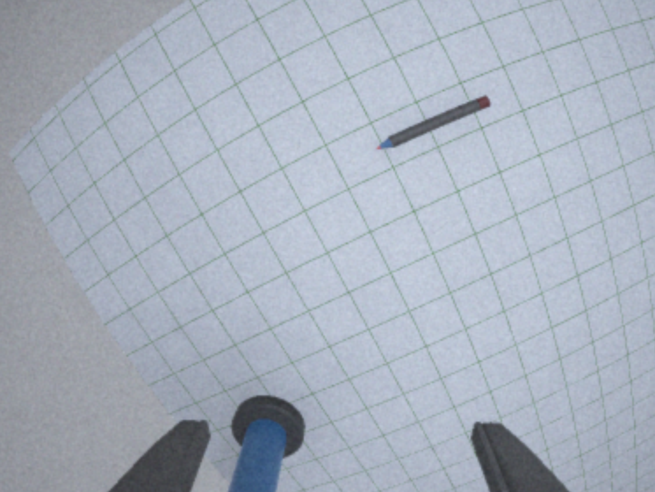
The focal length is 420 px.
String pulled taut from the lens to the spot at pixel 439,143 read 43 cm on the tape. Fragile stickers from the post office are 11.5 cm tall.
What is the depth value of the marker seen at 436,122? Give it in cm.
41.2
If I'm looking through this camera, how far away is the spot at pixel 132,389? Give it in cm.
152.8
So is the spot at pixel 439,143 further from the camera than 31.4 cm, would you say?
Yes.
